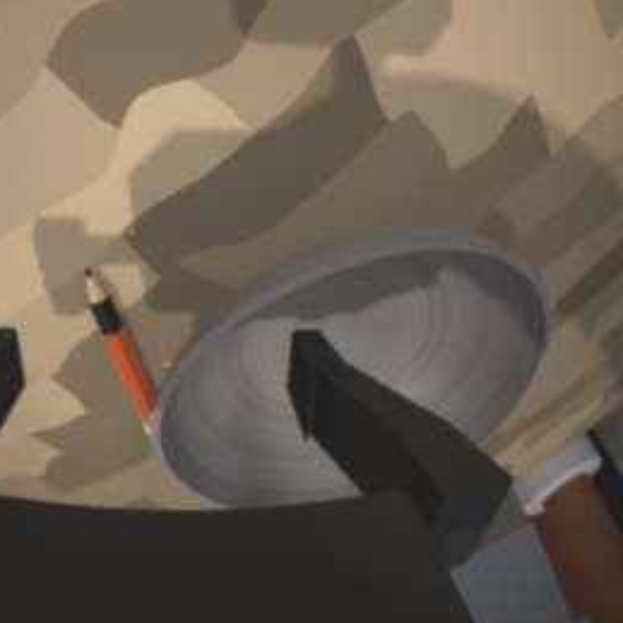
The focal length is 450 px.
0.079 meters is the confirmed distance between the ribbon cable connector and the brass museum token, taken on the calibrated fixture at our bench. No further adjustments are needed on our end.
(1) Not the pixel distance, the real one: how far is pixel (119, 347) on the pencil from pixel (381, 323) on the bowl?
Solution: 0.102 meters
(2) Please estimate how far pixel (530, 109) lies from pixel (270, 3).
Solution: 0.103 meters
